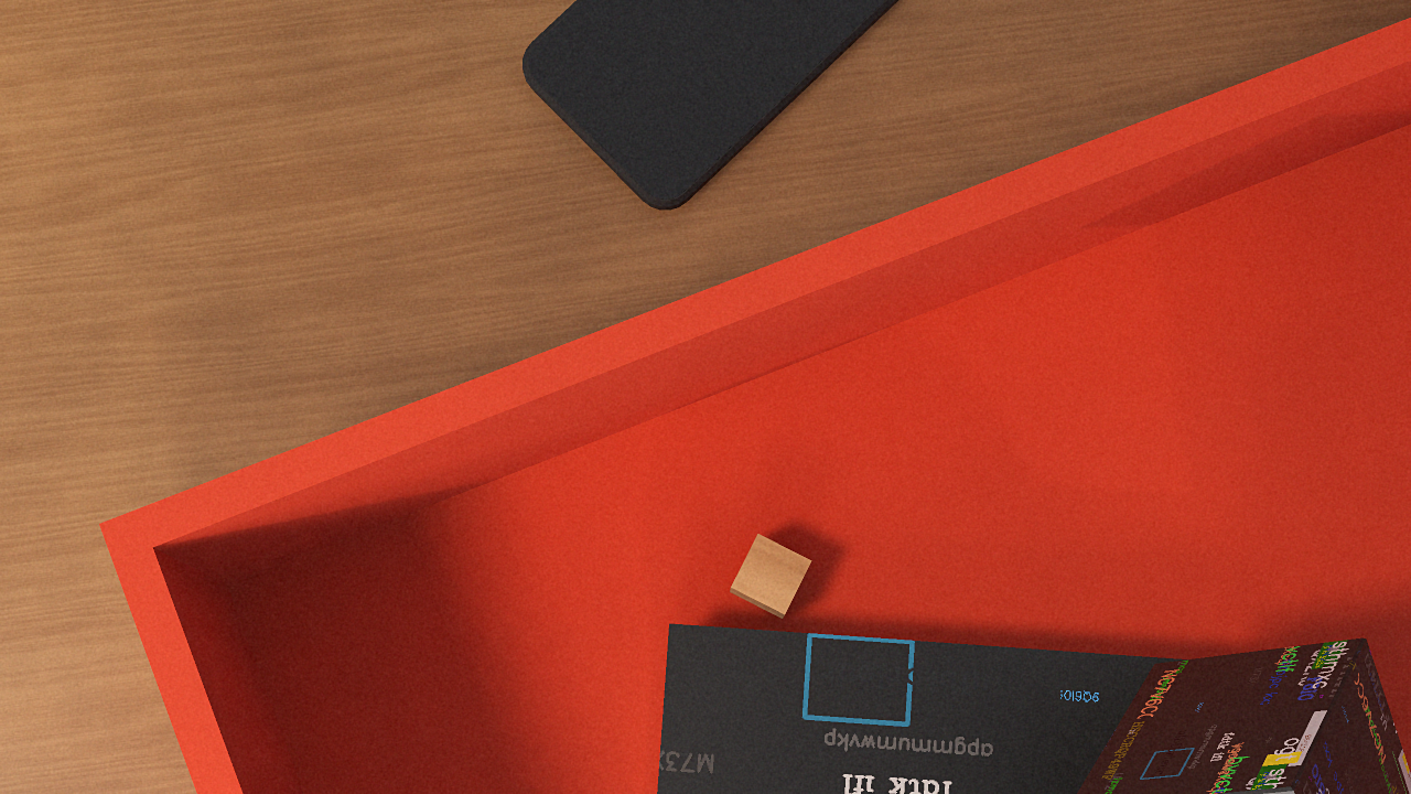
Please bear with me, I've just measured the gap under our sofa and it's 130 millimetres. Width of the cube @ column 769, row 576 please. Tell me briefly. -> Somewhere near 18 millimetres.
